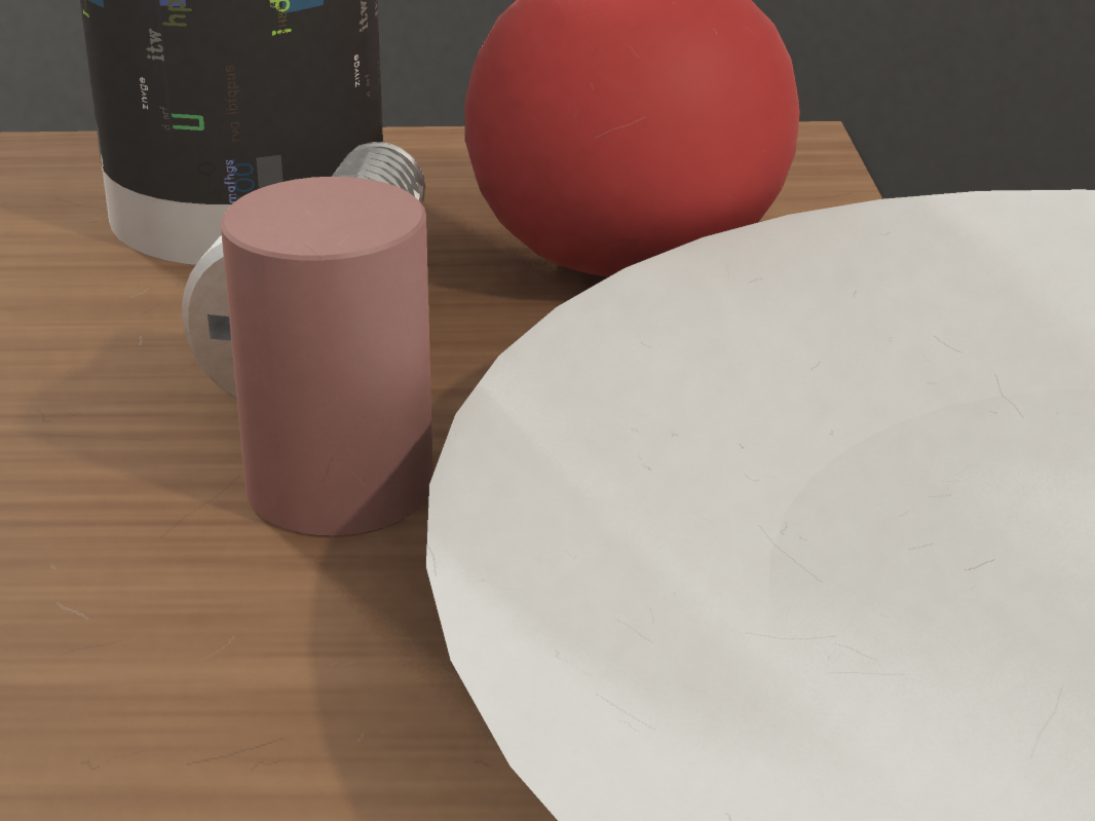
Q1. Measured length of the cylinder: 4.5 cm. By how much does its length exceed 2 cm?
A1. That comes to 2.5 cm.

